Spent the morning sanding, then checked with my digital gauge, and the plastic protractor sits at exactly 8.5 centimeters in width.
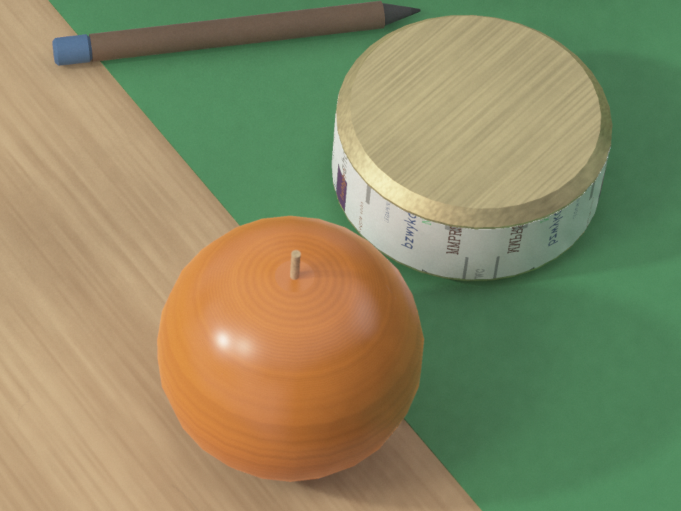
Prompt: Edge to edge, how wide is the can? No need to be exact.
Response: That'd be about 8 centimeters.

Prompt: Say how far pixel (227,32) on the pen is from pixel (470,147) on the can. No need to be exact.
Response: I get 10 centimeters.

